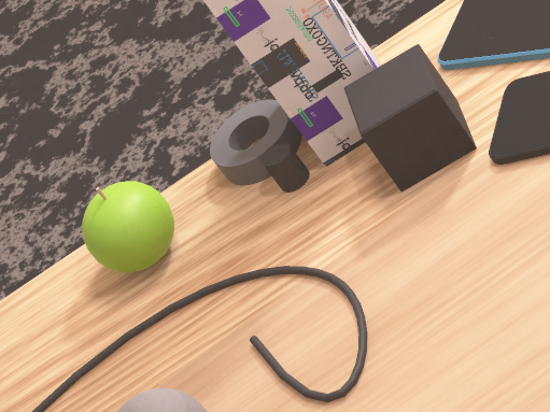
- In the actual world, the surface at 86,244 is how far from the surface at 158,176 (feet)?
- 5.3 feet
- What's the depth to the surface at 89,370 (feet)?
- 6.7 feet
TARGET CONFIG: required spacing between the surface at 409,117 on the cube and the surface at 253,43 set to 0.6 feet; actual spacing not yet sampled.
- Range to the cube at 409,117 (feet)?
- 6.4 feet
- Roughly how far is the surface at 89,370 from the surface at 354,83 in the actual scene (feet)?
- 0.8 feet
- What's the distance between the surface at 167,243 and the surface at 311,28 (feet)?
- 0.6 feet
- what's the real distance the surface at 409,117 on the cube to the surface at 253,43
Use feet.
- 0.4 feet
